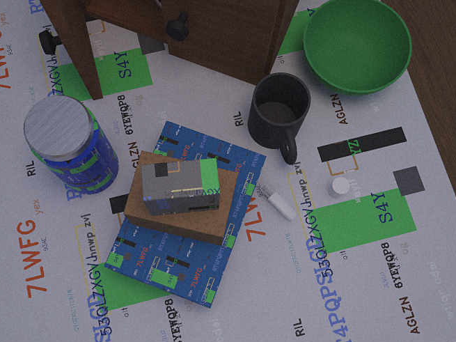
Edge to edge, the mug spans 6.5 centimetres.
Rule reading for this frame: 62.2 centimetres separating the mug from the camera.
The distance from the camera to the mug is 62.2 centimetres.
